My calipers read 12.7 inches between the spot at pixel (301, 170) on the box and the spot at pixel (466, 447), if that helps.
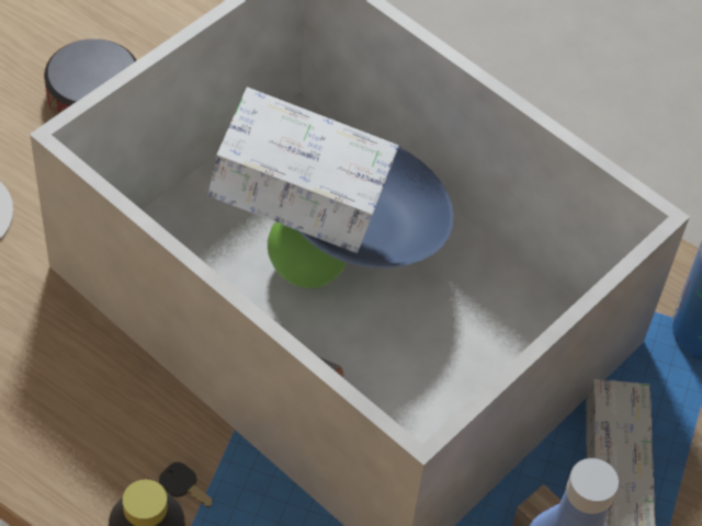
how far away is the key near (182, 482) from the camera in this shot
66.5 inches

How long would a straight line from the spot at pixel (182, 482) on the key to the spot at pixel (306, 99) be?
21.2 inches

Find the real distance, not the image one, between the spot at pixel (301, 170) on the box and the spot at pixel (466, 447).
12.7 inches

